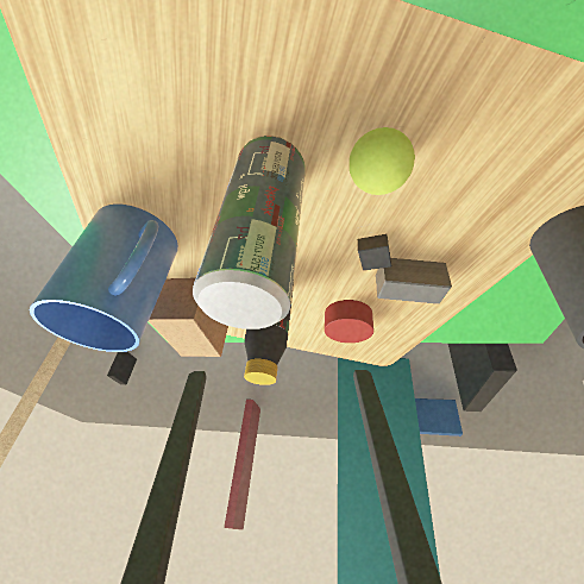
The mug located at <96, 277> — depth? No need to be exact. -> 0.25m
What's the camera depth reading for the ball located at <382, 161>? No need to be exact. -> 0.2m
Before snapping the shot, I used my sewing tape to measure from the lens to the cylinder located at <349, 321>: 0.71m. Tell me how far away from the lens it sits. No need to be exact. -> 0.71m
